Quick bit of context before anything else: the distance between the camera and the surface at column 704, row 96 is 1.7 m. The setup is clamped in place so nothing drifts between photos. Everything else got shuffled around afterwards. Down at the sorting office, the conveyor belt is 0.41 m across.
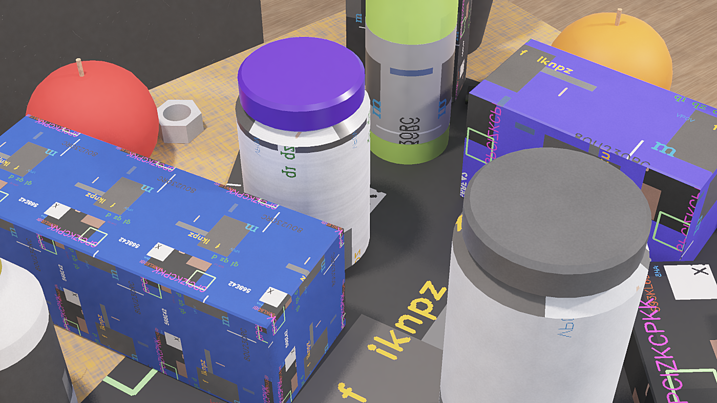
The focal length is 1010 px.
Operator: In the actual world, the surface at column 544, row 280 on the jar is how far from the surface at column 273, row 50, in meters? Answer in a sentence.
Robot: The segment joining the surface at column 544, row 280 on the jar and the surface at column 273, row 50 has a length of 0.21 m.
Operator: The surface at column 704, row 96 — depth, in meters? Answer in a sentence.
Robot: Measured from the camera, the surface at column 704, row 96 is 1.7 m away.
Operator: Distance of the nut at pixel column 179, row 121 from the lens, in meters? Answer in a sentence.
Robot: The nut at pixel column 179, row 121 is at a depth of 0.6 m.
